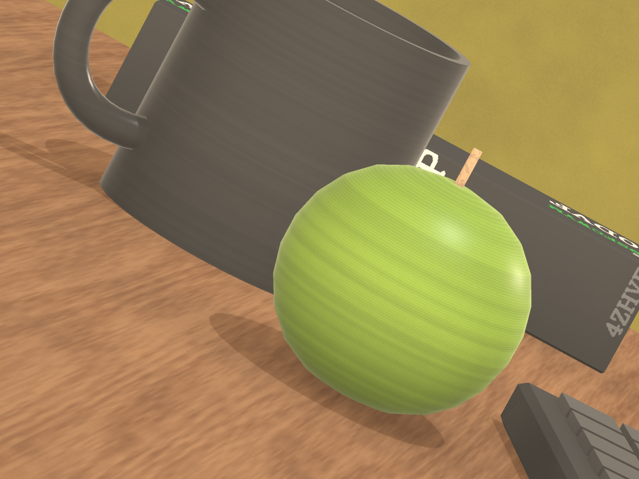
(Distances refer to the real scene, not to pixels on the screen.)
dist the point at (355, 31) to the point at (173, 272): 3.3 inches
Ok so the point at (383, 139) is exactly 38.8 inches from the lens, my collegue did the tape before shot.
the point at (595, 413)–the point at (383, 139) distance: 3.8 inches
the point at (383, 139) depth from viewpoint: 38.8 inches
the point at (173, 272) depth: 37.2 inches
